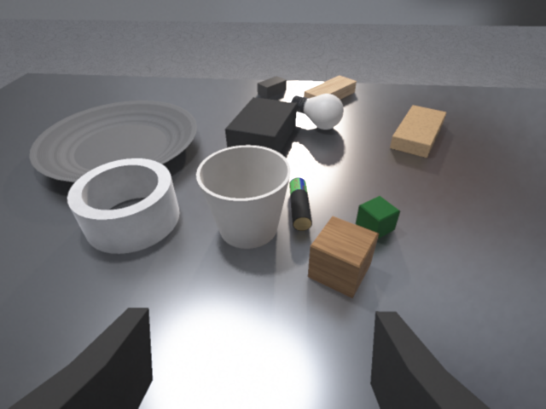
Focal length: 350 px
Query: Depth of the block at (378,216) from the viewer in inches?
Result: 13.7 inches, roughly.
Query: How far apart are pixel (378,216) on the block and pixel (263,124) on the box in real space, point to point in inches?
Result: Roughly 8.4 inches.
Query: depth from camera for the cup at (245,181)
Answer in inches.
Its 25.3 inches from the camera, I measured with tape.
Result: Depth: 25.3 inches.
